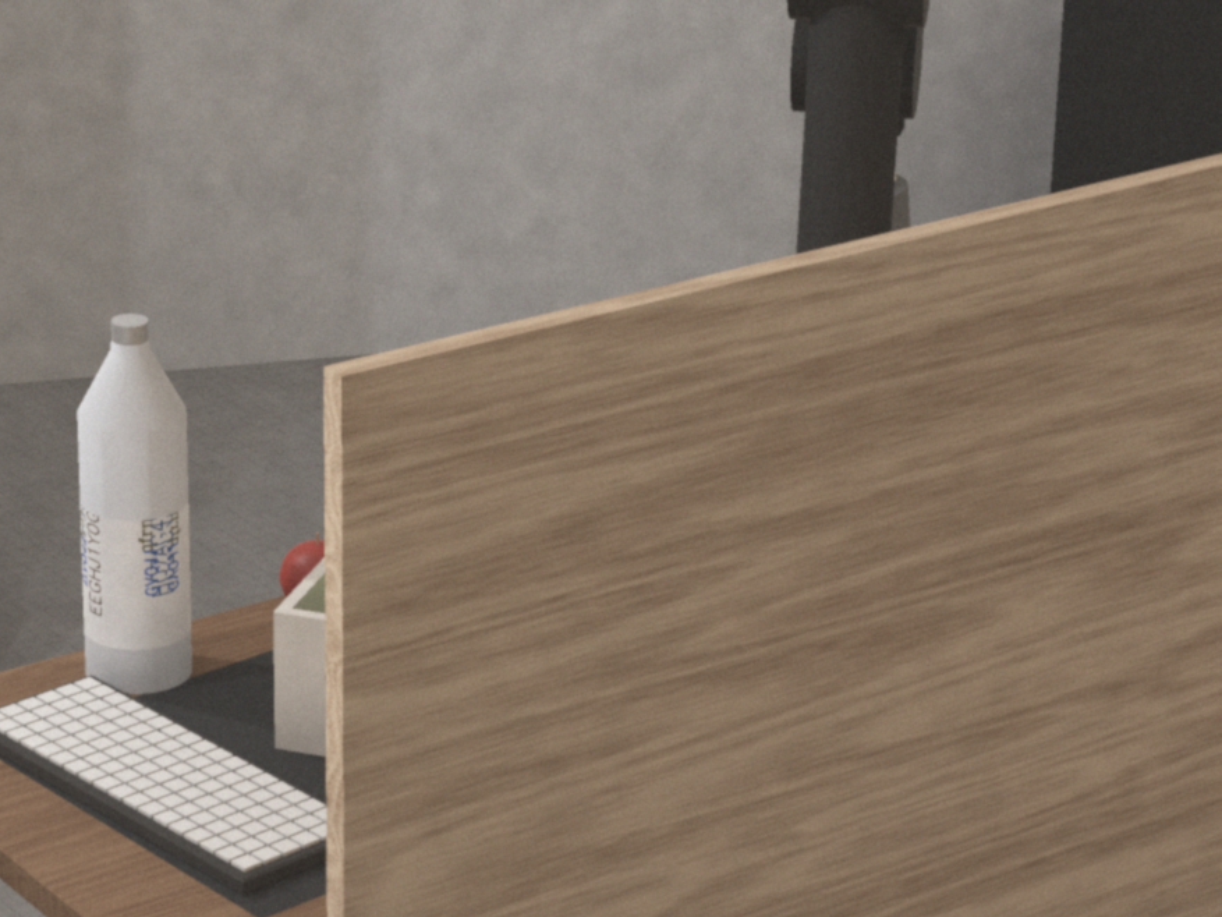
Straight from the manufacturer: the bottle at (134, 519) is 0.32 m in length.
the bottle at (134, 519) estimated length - 0.32 m
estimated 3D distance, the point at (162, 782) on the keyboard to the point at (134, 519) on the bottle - 0.24 m
